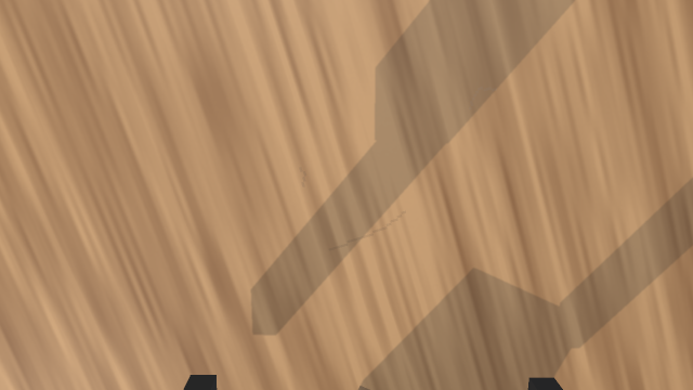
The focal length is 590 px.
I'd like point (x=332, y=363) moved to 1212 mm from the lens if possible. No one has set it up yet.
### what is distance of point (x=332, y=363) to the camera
Around 143 mm.

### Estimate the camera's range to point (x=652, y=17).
About 125 mm.

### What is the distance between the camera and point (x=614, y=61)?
Looks like 127 mm.

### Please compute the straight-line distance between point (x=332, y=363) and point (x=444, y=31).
The distance is about 80 mm.

